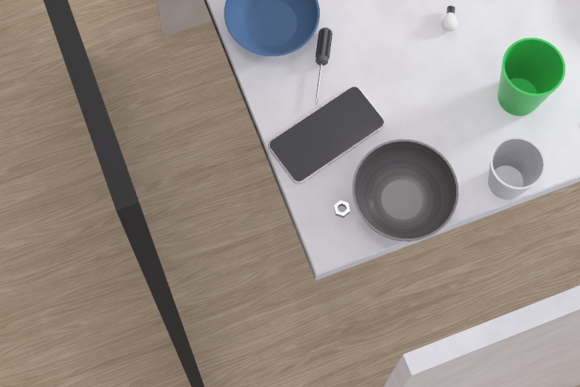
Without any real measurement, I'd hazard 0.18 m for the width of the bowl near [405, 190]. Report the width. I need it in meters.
0.14 m.
